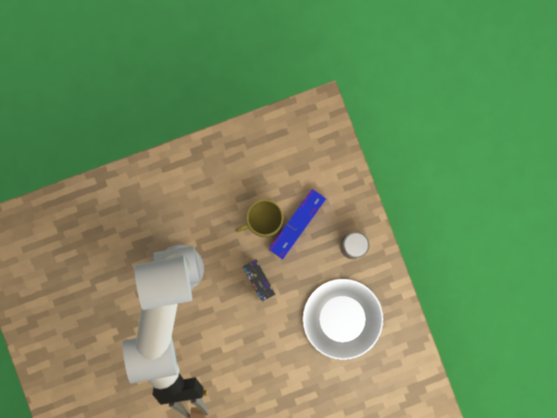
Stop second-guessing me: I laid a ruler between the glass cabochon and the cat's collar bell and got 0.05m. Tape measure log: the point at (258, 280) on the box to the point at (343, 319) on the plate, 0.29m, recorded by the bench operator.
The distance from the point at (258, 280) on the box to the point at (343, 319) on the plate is 0.29m.
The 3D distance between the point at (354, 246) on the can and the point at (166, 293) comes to 0.74m.
